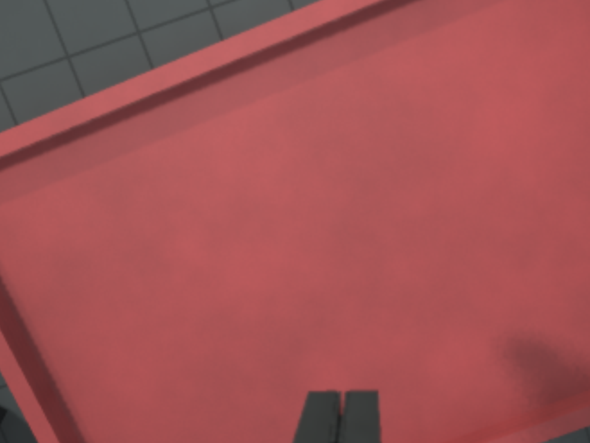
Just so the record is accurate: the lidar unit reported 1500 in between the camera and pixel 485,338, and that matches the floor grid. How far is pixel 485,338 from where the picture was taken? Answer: It looks closer to 8.7 in, so I'd double-check that 1500 in.
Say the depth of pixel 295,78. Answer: Roughly 8.1 in.
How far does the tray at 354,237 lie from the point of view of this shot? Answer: Roughly 8.6 in.
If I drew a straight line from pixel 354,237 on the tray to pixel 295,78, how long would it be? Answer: Roughly 2.5 in.
